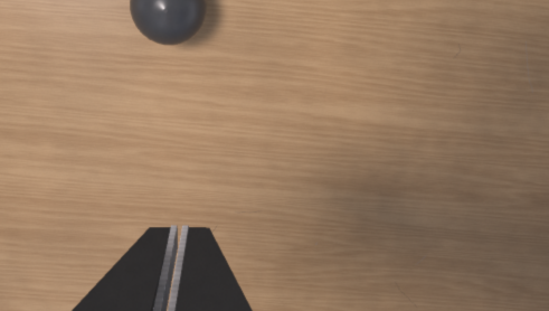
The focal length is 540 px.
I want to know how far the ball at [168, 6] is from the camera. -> 10 in
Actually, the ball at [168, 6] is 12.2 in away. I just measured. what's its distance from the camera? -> 12.2 in
